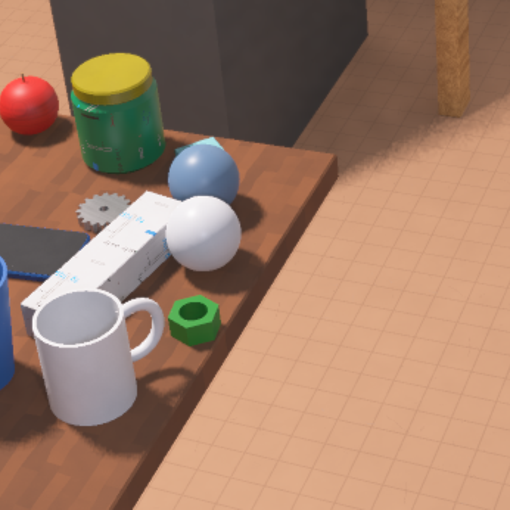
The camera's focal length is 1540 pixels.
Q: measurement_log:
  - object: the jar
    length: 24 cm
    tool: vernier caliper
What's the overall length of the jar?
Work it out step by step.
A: True size ≈ 24.0 cm (from the question)
Answer: 24.0 cm
